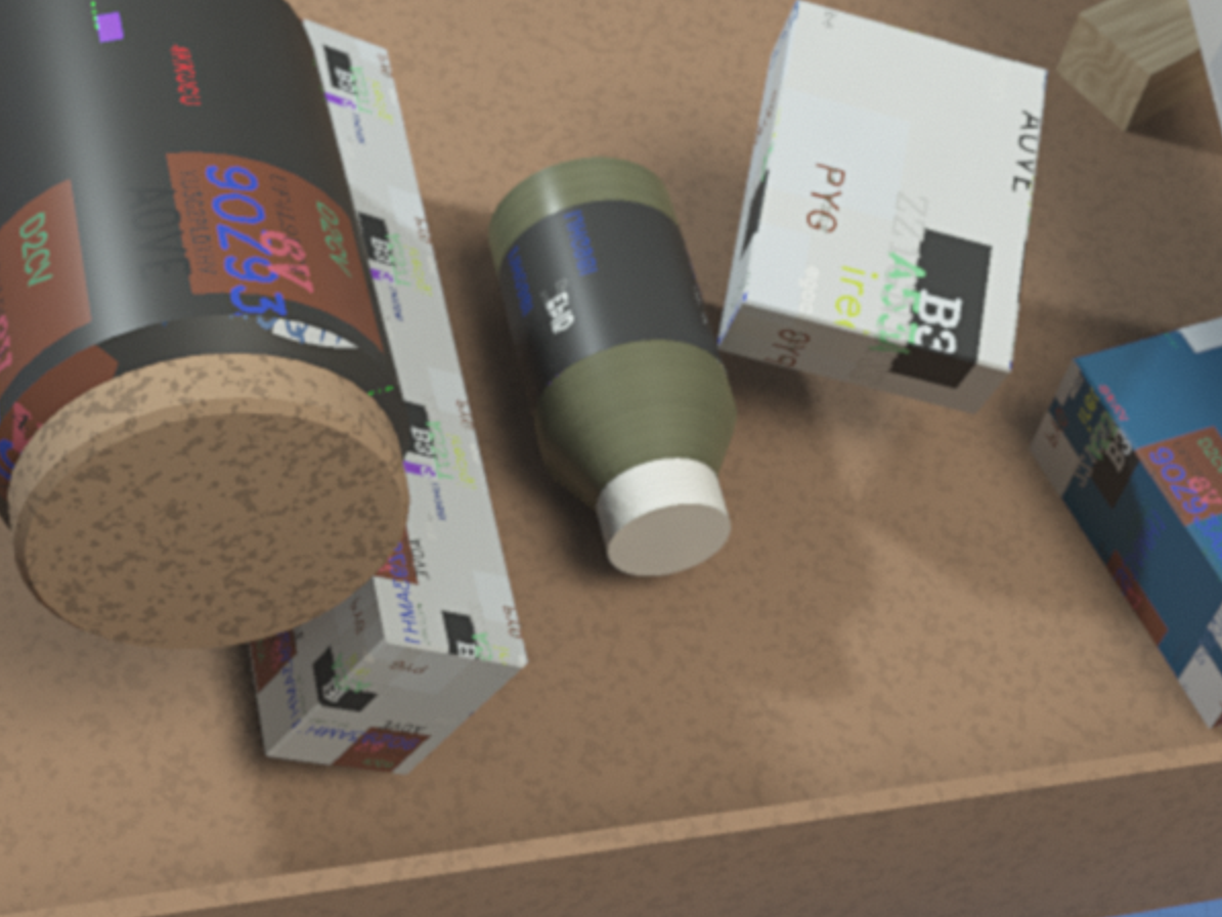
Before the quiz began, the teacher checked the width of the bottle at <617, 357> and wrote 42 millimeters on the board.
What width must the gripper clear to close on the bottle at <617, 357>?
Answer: 42 millimeters
